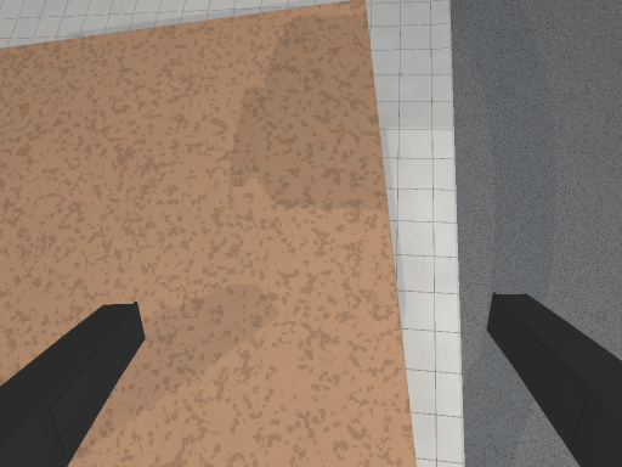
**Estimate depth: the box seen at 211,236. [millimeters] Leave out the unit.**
177

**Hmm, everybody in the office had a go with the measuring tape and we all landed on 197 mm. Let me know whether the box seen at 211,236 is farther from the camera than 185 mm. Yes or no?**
yes

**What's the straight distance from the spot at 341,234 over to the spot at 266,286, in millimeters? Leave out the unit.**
45

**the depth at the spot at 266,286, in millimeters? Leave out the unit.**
186

